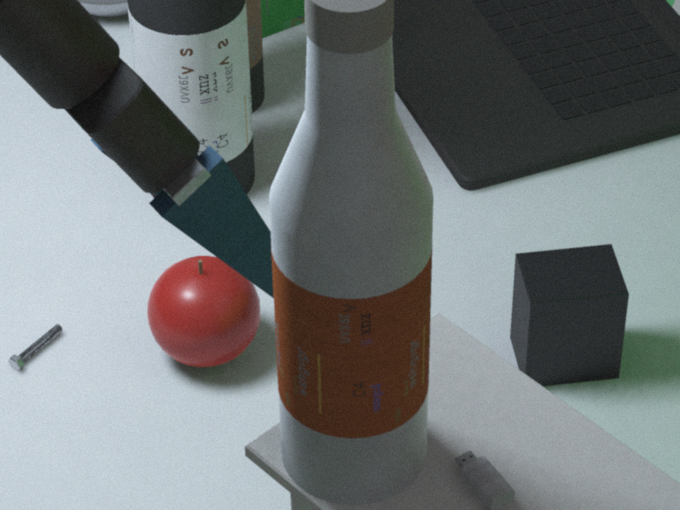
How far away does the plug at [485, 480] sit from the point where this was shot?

31.2 inches

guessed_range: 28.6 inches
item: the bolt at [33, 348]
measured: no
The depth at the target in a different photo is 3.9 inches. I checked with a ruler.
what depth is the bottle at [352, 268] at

27.8 inches

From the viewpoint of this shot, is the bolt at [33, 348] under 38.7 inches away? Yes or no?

no

